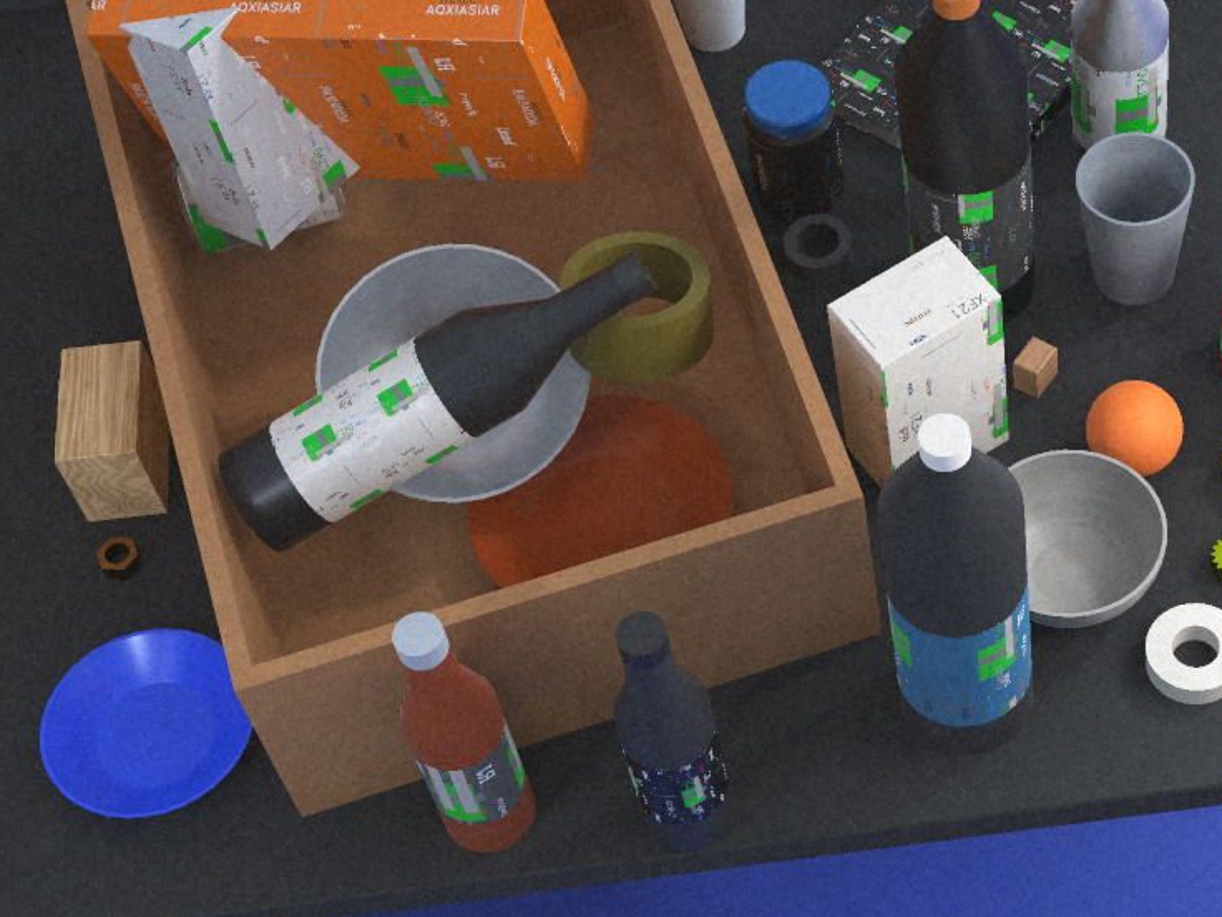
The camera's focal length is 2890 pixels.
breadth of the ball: 0.06 m
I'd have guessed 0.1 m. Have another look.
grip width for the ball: 0.06 m
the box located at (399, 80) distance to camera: 1.92 m
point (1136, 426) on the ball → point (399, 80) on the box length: 0.54 m
